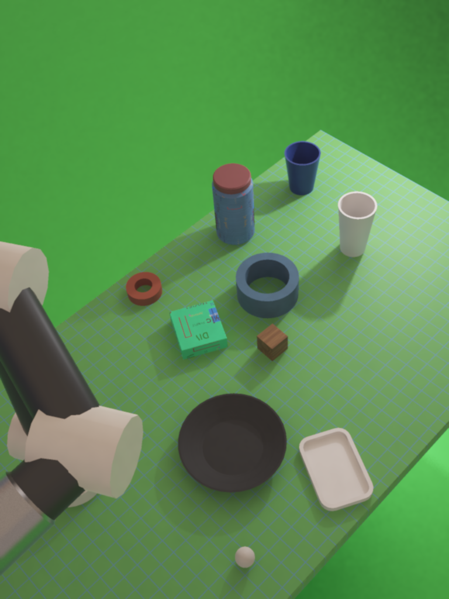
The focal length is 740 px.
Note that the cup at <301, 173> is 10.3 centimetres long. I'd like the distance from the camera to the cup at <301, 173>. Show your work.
Real span ~ 10.3 cm (from the question)
Endpoints: (302, 141), (302, 195)
Span in the image = 195 - 141 = 54 px
Distance from the camera = focal length * real span / span in the image = 740 * 10.3 / 54 = 141.1 cm
